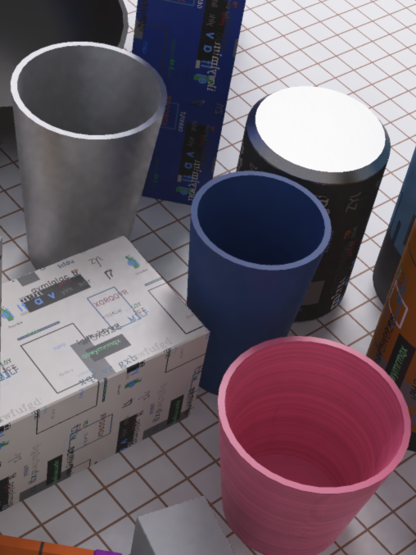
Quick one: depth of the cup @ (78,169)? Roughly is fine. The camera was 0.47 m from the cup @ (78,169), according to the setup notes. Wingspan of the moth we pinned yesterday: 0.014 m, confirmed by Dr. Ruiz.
0.47 m
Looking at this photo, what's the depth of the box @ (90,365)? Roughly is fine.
0.43 m
